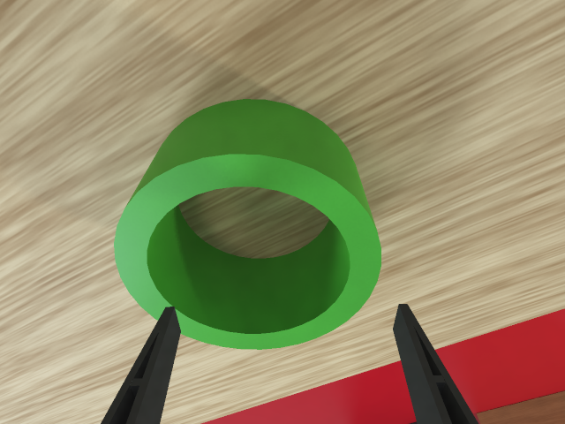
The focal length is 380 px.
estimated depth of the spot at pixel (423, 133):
16.2 cm
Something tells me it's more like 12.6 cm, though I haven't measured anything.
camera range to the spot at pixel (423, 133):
16.2 cm
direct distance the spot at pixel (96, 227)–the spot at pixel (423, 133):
16.3 cm
